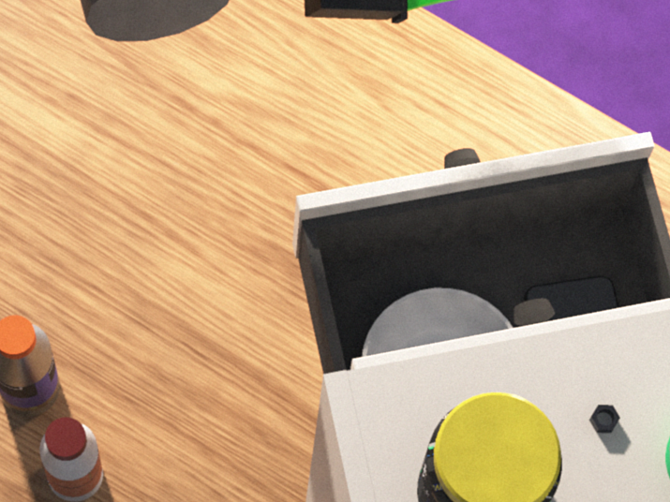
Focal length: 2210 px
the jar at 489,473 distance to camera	4.2 ft.
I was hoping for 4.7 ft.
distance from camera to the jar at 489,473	4.2 ft.
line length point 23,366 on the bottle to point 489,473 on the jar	1.6 ft.
